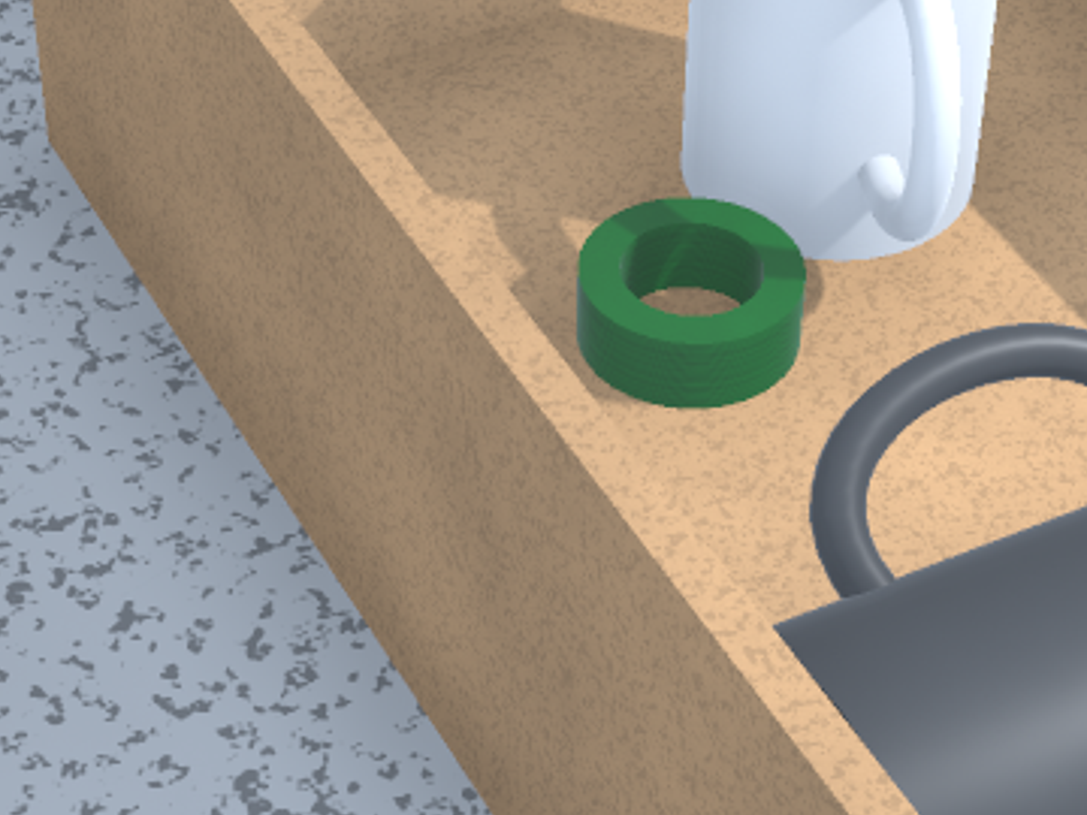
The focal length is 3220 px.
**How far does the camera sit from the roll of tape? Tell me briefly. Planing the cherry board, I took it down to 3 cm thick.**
I'd estimate 69 cm.

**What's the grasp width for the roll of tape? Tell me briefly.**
Close to 5 cm.

